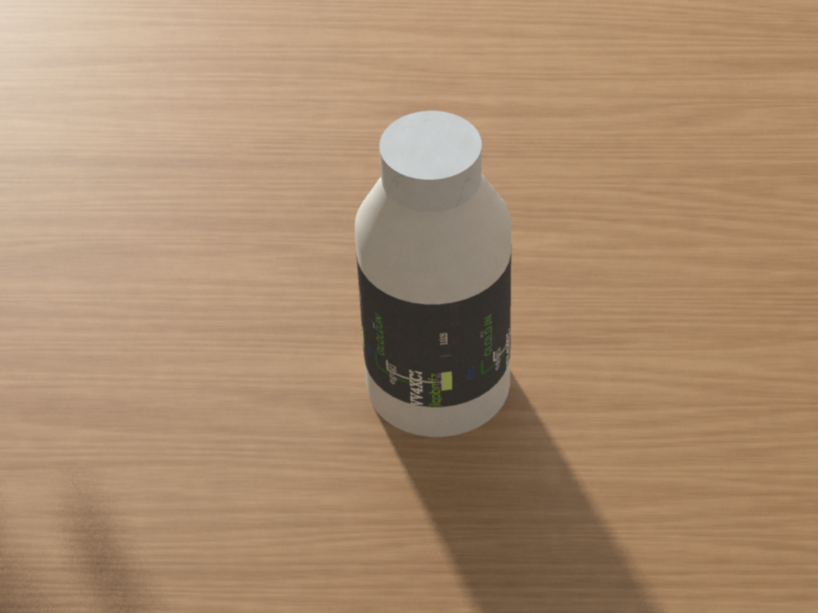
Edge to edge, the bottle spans 5 centimeters.
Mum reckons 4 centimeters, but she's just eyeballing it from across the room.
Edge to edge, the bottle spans 5 centimeters.
